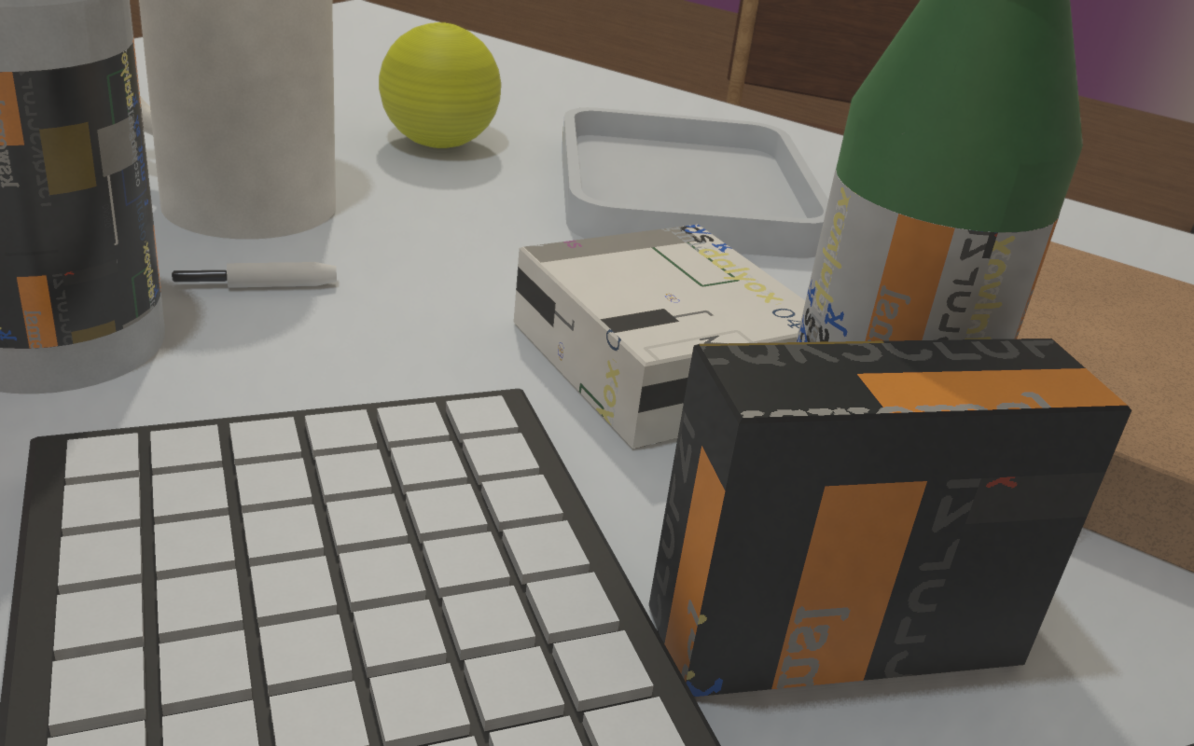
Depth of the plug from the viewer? The plug has a depth from the camera of 38 cm.
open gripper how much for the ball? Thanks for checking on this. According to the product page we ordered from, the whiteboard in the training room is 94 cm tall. Measured across, the ball comes to 5 cm.
